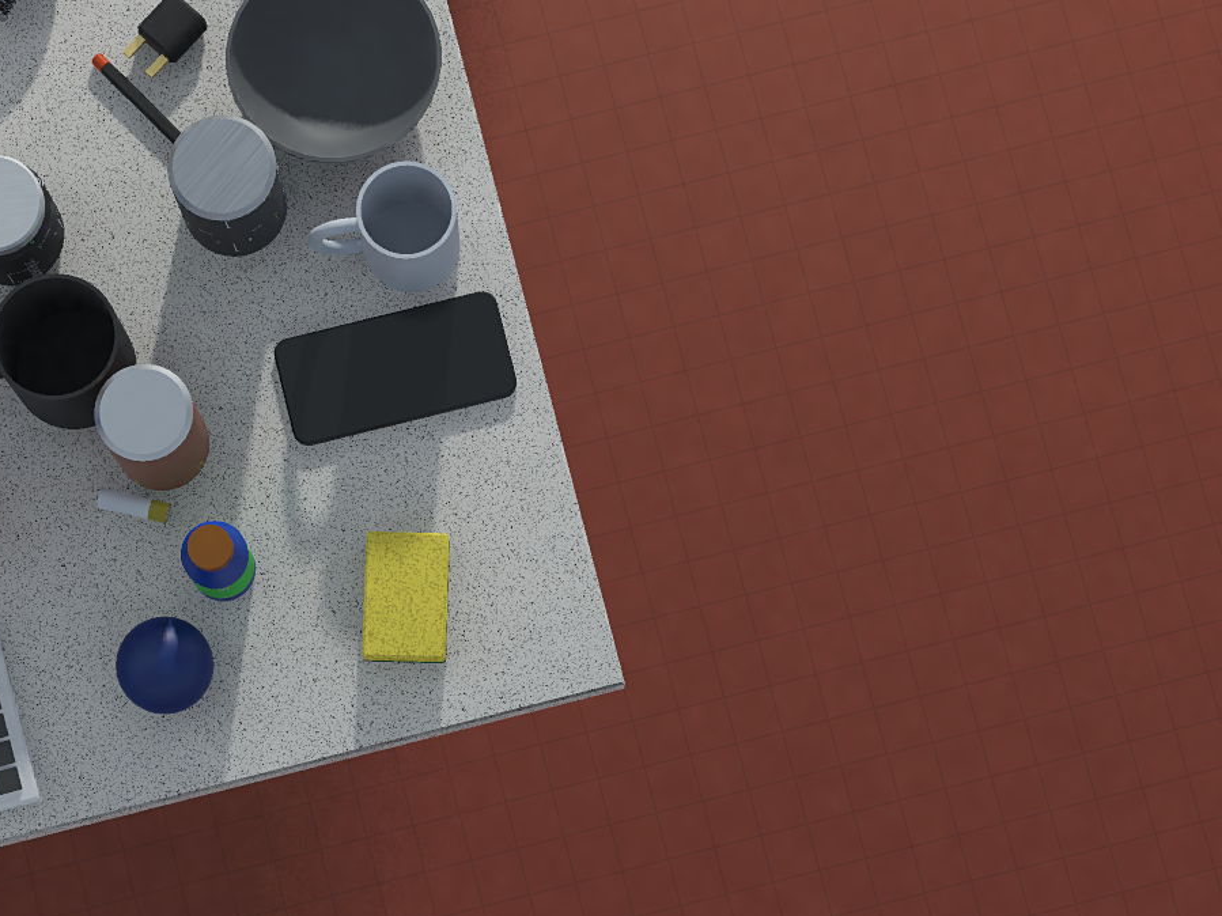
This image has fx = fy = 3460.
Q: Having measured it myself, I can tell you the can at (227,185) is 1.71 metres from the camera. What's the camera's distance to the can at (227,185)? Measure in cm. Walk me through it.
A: Distance ≈ 171.0 cm (as stated)
No estimate is needed, so the answer is 171.0 cm.
